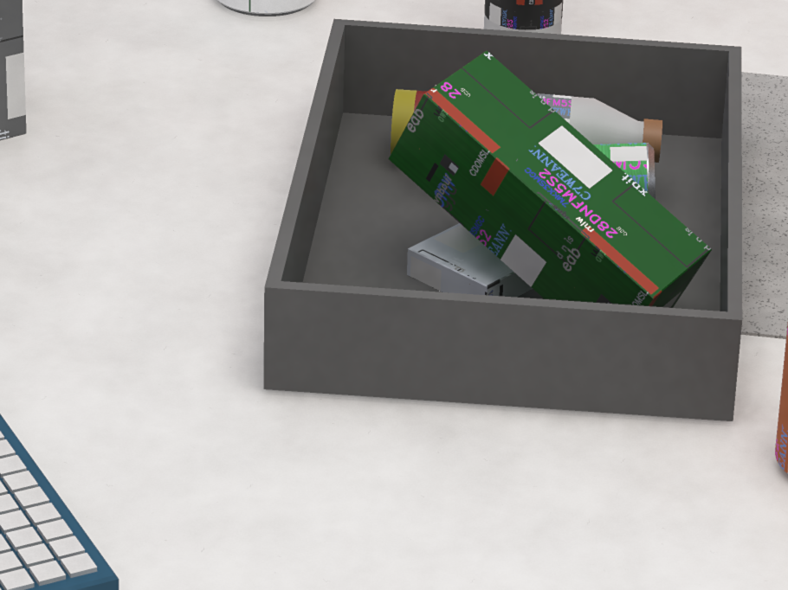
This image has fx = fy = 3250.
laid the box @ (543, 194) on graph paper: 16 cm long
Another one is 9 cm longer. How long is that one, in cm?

25 cm

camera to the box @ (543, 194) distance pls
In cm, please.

roughly 160 cm

